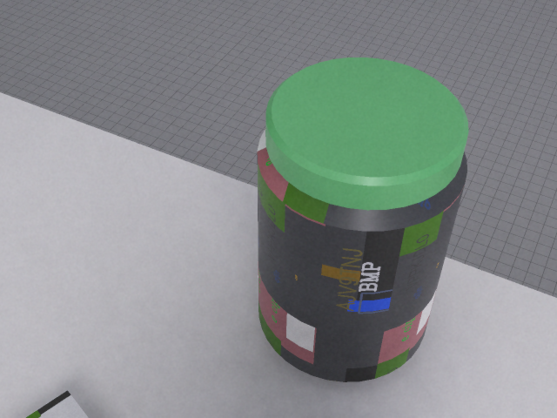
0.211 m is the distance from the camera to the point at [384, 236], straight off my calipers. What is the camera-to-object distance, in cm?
21.1cm
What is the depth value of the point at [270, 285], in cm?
25.2cm
